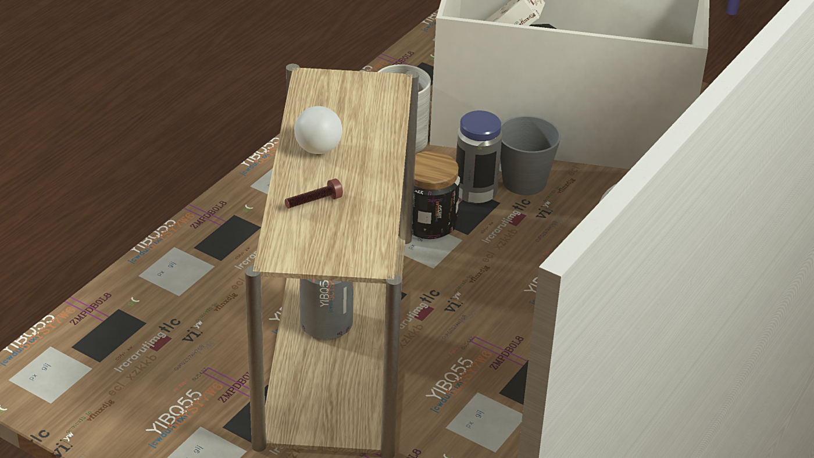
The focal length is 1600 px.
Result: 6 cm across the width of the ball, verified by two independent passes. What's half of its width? 3 cm
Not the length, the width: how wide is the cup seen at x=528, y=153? about 8 cm
